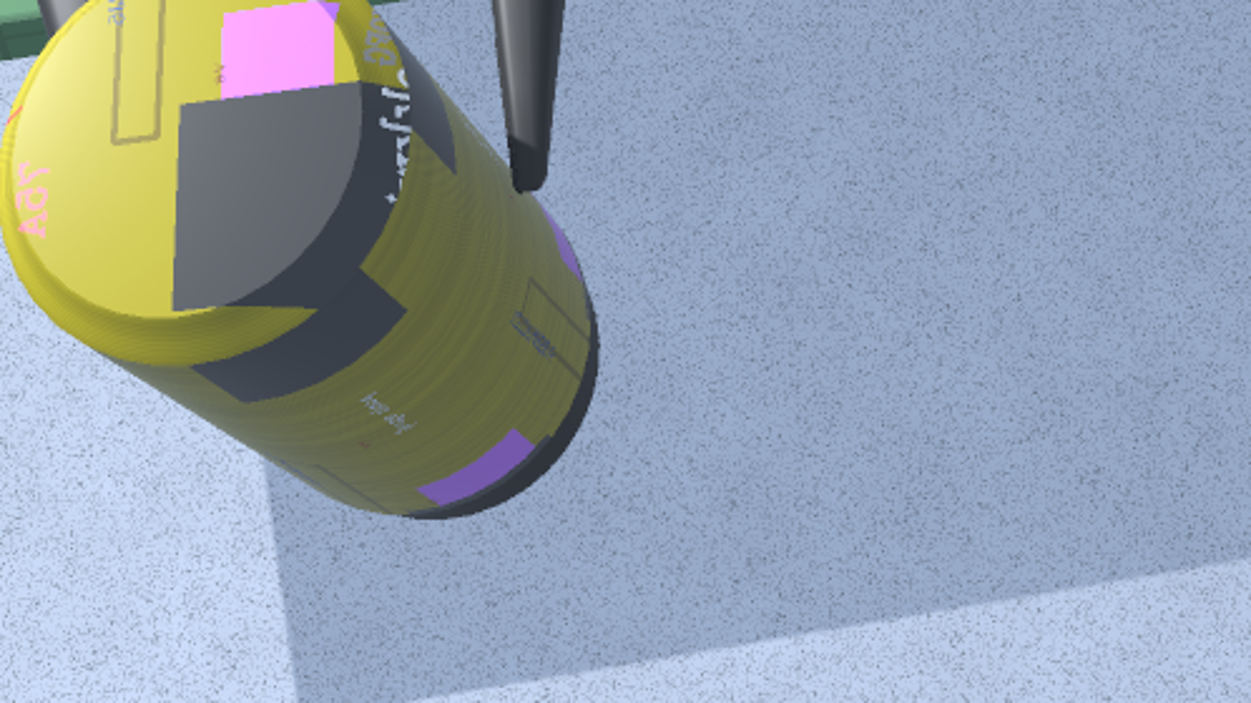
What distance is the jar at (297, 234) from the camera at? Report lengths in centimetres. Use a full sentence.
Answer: The jar at (297, 234) sits 38.8 cm from the camera.
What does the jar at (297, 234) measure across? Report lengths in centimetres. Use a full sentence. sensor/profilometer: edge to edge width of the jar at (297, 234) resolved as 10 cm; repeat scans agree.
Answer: The jar at (297, 234) has a width of 10 cm.
